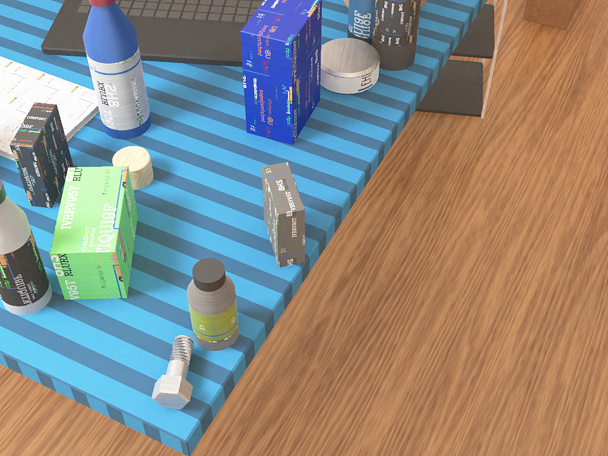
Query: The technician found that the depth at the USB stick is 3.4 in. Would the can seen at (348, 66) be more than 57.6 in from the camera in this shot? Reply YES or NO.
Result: NO
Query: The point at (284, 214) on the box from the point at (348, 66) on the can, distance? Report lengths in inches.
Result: 12.6
